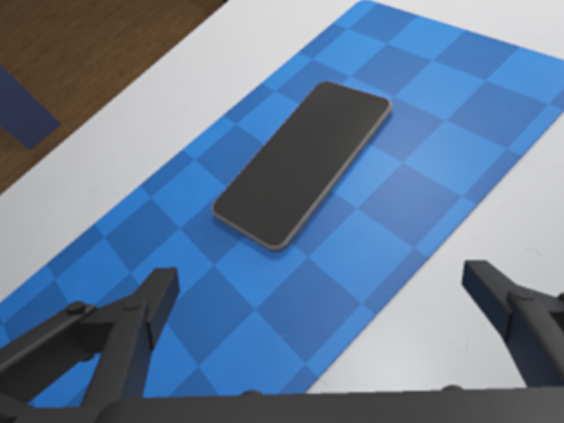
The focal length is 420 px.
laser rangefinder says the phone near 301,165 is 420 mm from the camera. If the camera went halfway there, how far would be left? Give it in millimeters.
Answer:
That would be 210 mm.
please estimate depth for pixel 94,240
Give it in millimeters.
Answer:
Pixel 94,240 is at a depth of 463 mm.
